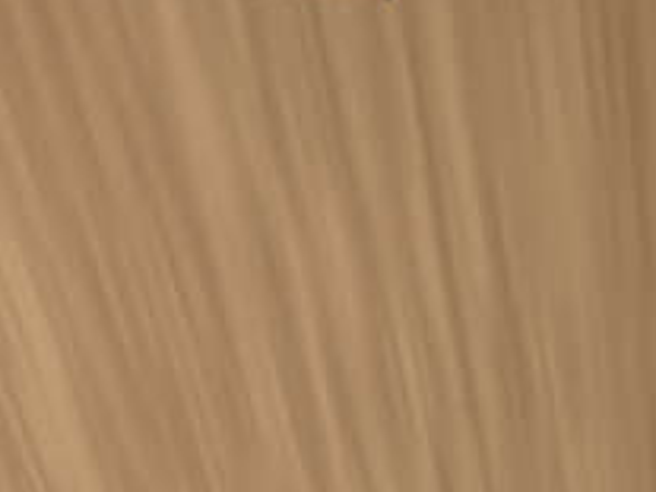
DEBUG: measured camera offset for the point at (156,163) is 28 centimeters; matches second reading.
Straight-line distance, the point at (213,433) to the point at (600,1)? 16.5 centimeters
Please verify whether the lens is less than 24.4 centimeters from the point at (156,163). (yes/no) no
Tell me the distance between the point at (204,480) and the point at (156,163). 9.9 centimeters
